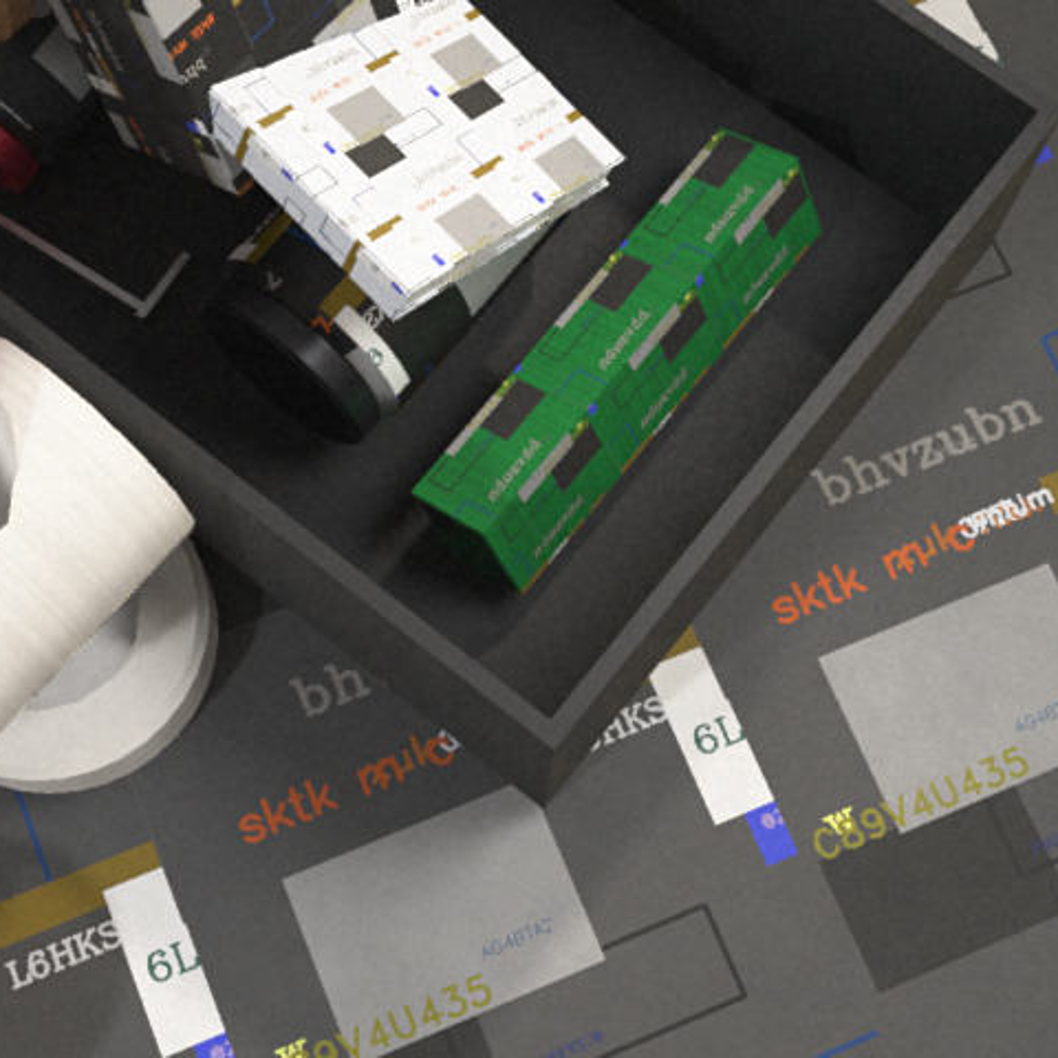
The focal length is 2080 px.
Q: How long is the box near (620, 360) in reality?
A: That's around 8 inches.
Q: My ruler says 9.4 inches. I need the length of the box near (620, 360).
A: You said it's 9.4 inches.
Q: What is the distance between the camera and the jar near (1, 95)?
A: The camera is 37.3 inches from the jar near (1, 95).
